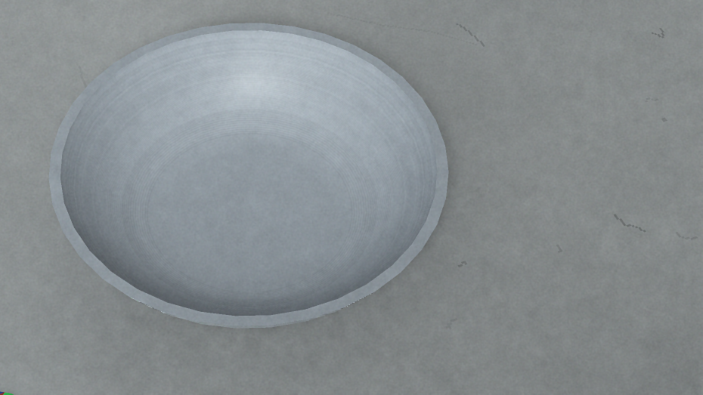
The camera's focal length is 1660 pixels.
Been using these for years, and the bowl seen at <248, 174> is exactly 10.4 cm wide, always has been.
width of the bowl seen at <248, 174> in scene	10.4 cm
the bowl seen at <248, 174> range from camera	46.1 cm
